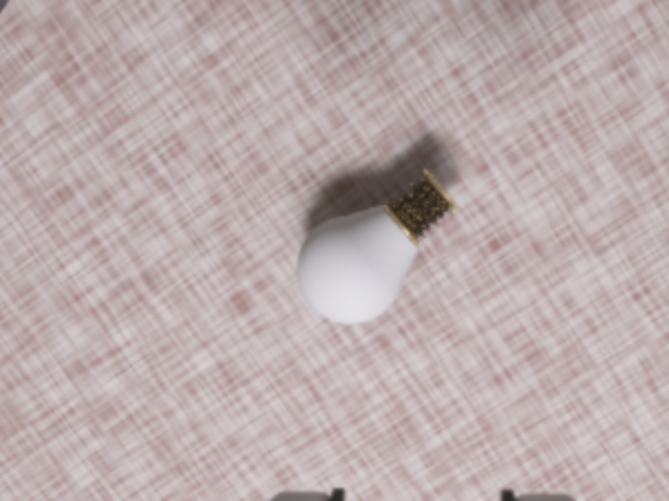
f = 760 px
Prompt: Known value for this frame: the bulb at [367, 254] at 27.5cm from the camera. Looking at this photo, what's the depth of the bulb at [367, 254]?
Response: 27.5cm

